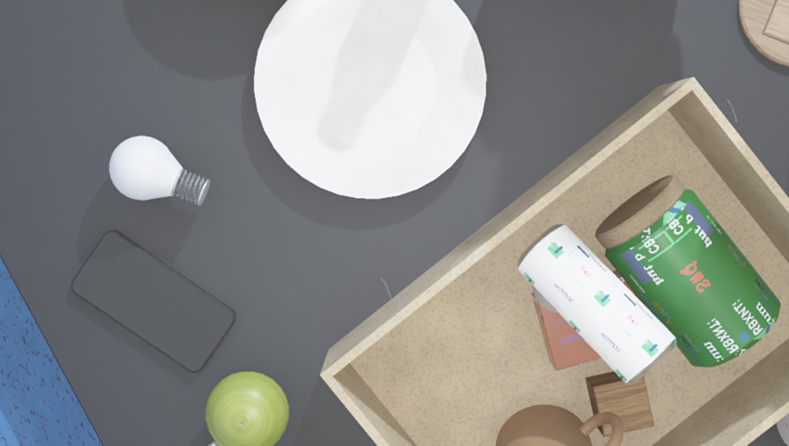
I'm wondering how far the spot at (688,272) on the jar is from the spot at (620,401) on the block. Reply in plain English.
Roughly 5.8in.

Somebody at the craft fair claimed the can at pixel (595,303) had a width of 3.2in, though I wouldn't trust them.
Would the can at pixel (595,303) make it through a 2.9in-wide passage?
Yes.

